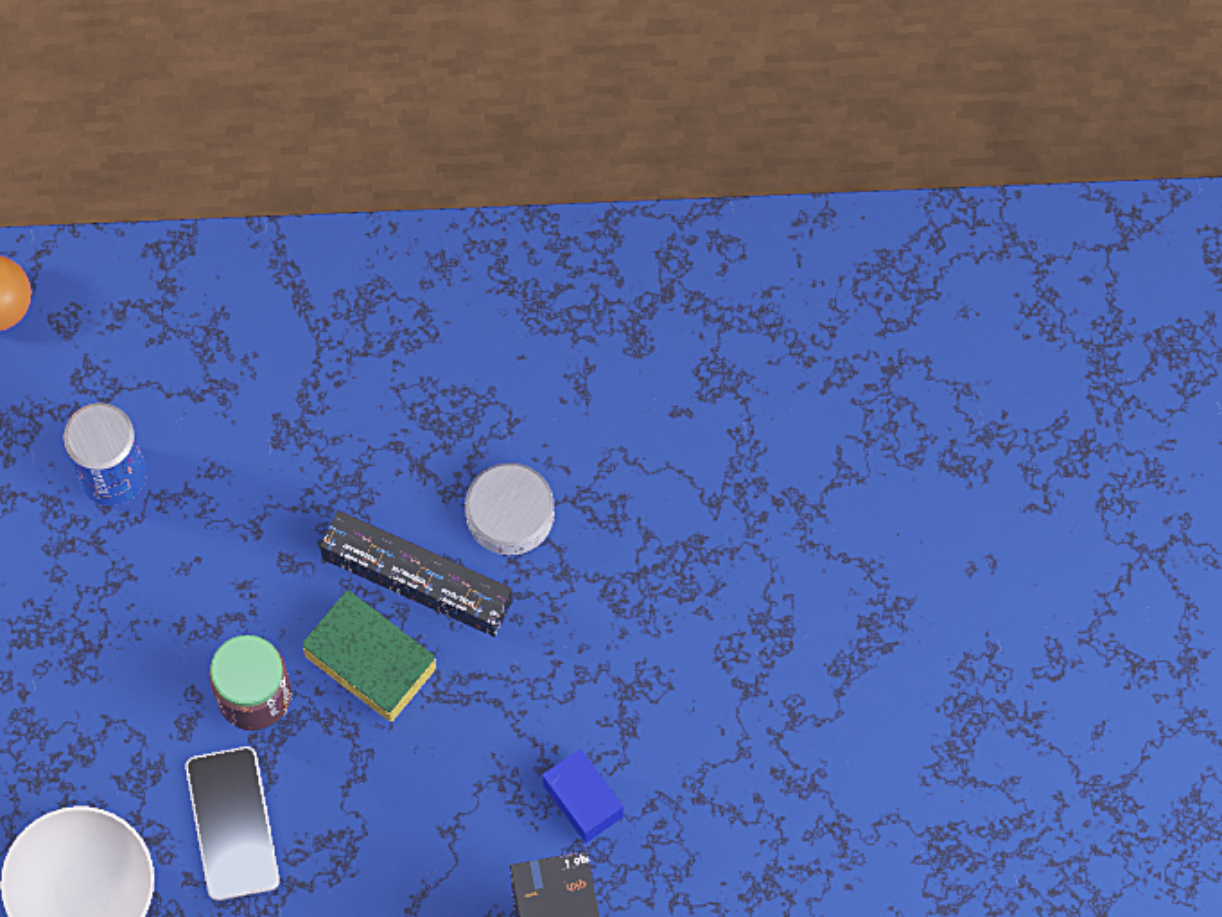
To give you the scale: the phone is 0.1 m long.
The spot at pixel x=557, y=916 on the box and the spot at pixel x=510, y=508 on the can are 0.33 m apart.
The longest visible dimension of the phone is 0.1 m.
